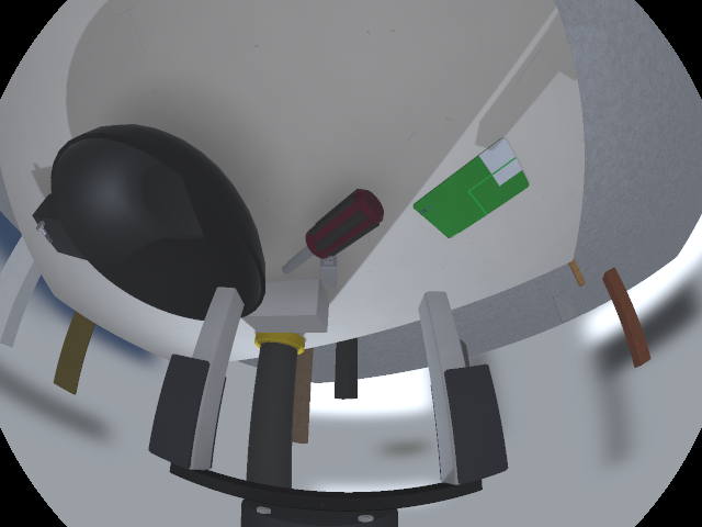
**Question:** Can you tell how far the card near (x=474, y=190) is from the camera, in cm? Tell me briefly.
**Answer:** I'd estimate 15.7 centimetres.

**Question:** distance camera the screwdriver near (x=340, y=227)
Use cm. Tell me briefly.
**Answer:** The depth is 15.6 centimetres.

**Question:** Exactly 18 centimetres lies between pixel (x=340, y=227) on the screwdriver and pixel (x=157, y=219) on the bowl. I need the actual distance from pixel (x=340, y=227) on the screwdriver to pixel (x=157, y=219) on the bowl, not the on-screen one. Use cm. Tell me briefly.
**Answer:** It comes to 18 centimetres.

